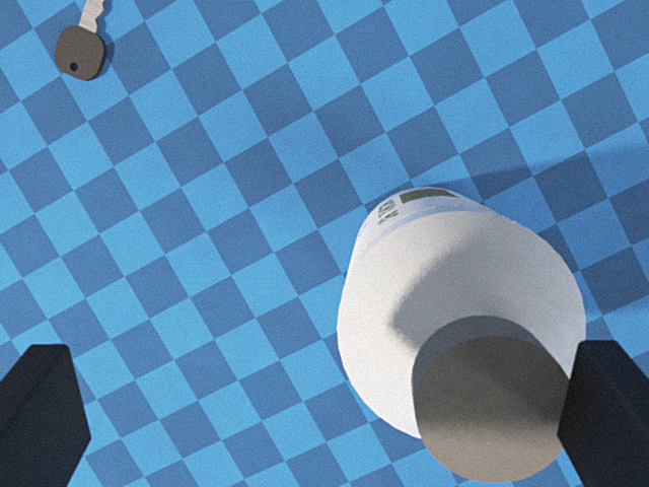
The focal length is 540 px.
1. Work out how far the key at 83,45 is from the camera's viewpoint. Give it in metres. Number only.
0.247
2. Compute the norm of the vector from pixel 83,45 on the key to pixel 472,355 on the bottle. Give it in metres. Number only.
0.23
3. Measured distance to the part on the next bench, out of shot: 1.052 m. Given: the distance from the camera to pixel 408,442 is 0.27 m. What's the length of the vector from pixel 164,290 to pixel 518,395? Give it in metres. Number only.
0.204
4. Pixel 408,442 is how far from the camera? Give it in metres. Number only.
0.27
